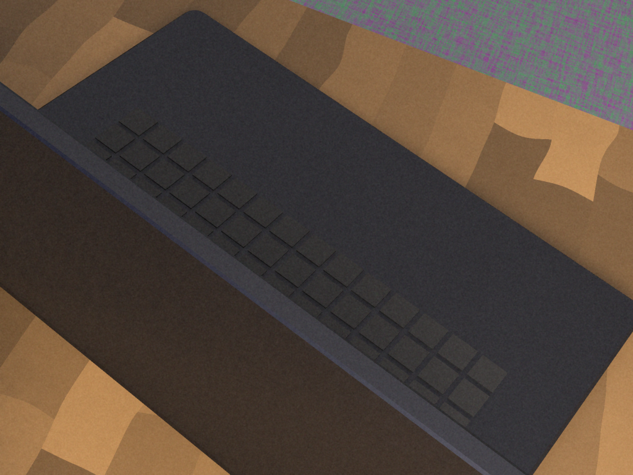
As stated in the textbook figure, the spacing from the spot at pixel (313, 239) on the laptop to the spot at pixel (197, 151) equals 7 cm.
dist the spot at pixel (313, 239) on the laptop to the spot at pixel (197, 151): 7 cm
